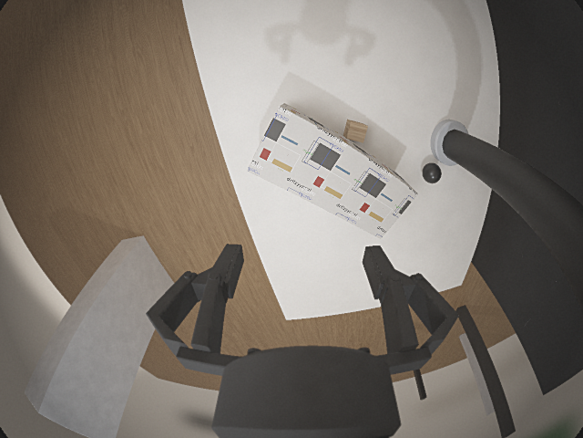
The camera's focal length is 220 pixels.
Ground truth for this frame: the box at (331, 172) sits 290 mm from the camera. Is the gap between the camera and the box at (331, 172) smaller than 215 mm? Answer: nope
